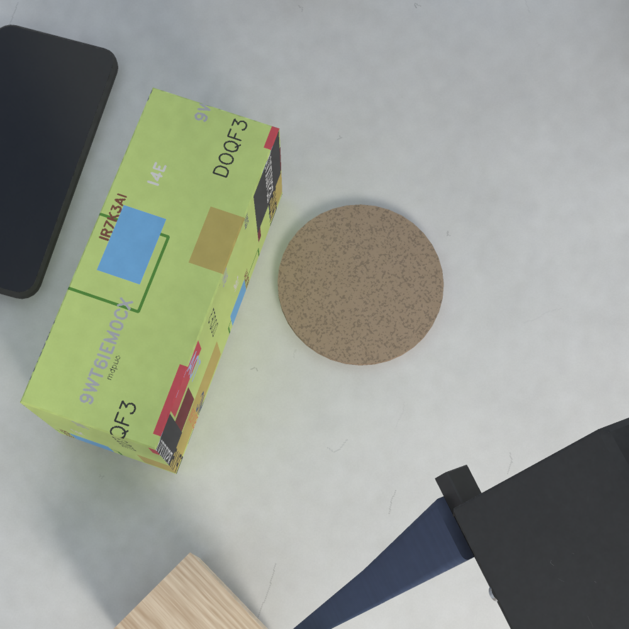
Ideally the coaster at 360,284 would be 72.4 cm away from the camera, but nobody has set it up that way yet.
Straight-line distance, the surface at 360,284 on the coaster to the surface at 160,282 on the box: 13.1 cm.
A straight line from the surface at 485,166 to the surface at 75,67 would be 23.8 cm long.
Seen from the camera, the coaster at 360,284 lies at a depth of 60.2 cm.
